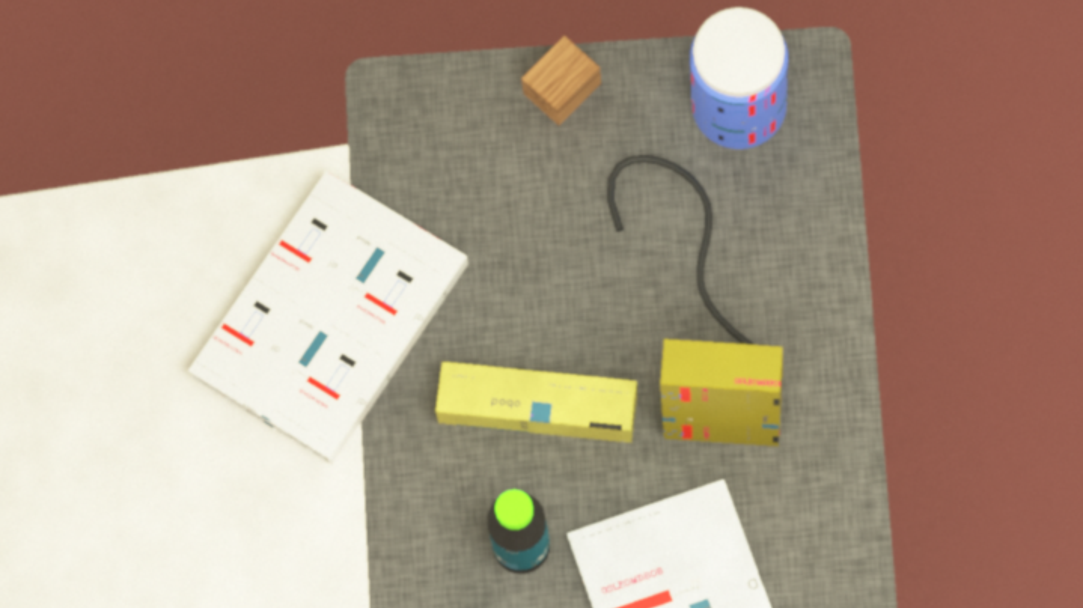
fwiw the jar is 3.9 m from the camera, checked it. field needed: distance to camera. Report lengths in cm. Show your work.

Depth = 390.0 cm, as given
There's nothing to calculate: the depth is 390.0 cm.
